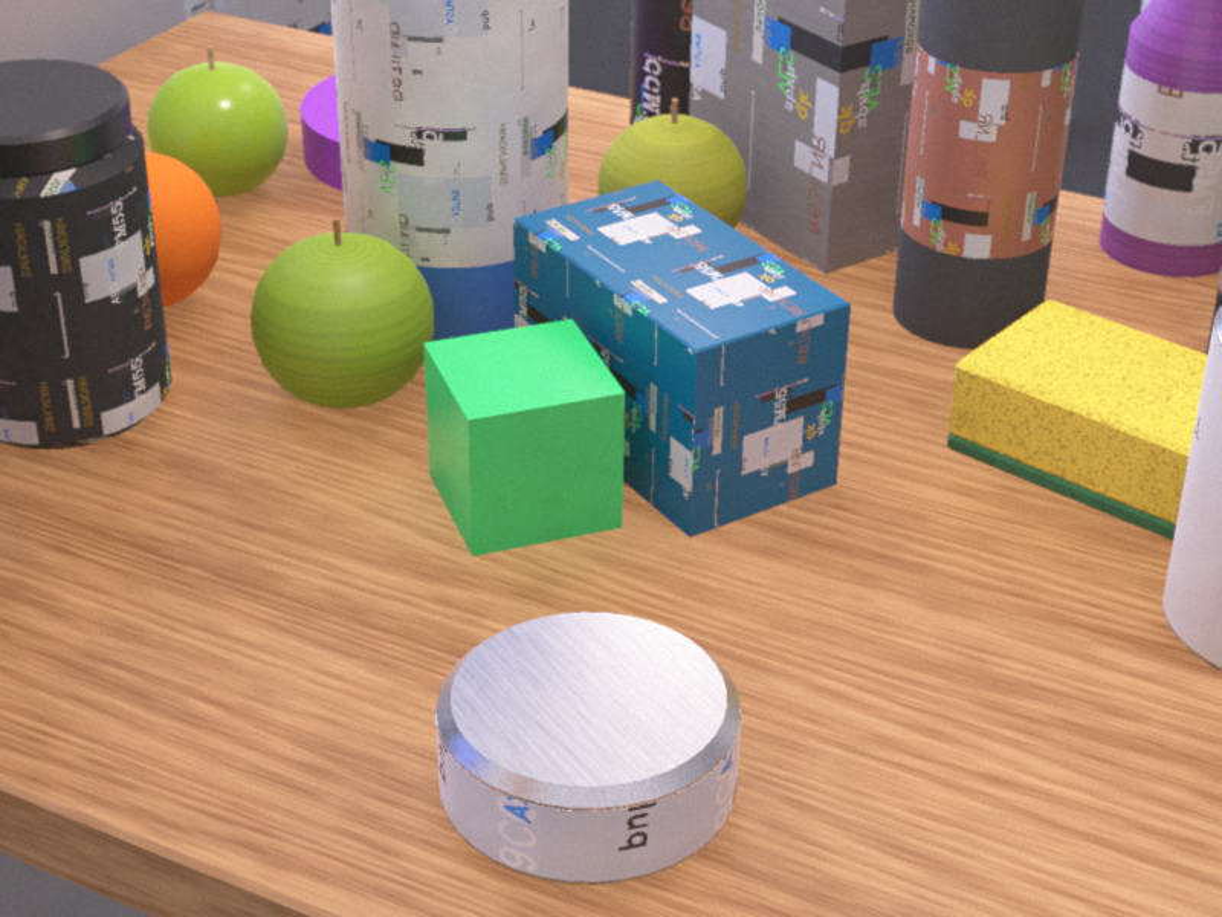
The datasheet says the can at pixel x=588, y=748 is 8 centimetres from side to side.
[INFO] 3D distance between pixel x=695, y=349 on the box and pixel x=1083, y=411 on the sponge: 14 centimetres.
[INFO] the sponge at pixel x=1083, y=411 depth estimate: 70 centimetres.
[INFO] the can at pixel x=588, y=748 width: 8 centimetres.
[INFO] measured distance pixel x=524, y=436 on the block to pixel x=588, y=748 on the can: 14 centimetres.
